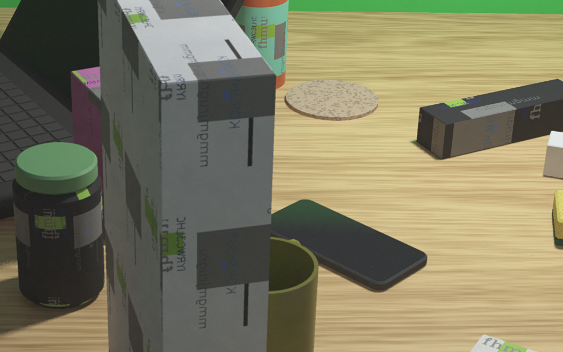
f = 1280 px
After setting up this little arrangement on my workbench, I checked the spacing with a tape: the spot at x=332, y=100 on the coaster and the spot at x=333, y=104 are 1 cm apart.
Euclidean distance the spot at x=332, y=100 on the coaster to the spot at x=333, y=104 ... 1 cm
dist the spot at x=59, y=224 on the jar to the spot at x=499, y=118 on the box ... 45 cm
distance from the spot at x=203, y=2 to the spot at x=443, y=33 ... 77 cm
